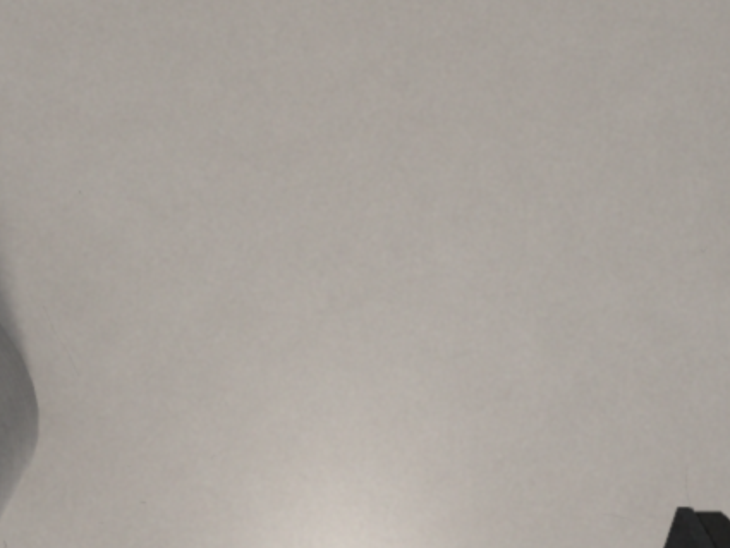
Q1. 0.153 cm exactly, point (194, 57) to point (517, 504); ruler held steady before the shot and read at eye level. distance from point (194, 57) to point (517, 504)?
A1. About 0.153 metres, going by the photo. Is 0.153 cm a typo?

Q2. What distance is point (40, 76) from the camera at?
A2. 0.164 metres

